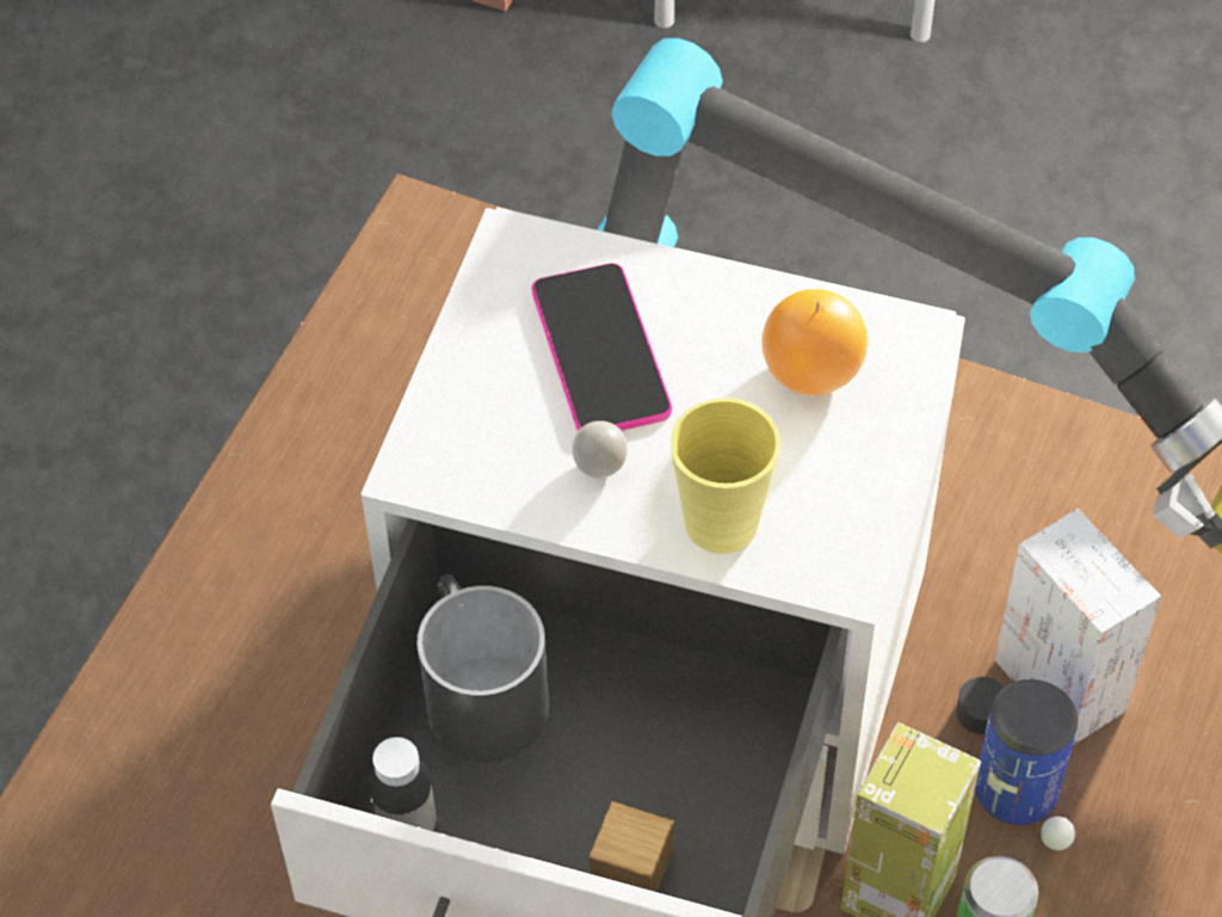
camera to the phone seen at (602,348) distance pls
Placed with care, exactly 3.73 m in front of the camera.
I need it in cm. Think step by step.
Distance = 373.0 cm (given)
No estimate is needed, so the answer is 373.0 cm.
